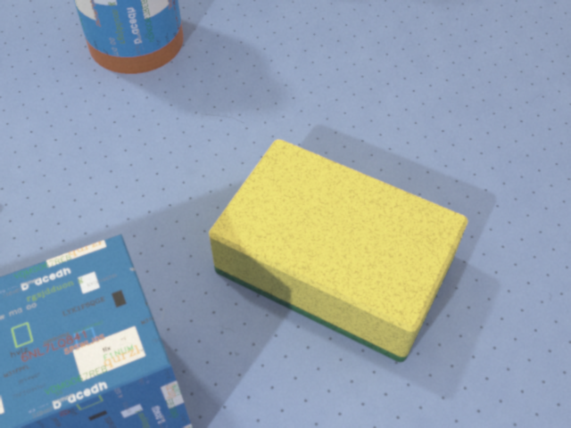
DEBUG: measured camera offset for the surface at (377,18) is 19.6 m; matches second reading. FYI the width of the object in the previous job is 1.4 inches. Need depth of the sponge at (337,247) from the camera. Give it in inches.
about 13.6 inches
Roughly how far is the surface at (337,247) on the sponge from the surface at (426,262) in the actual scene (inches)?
about 1.7 inches
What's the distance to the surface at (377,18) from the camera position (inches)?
About 19.6 inches, going by the photo. Is 19.6 m a typo?
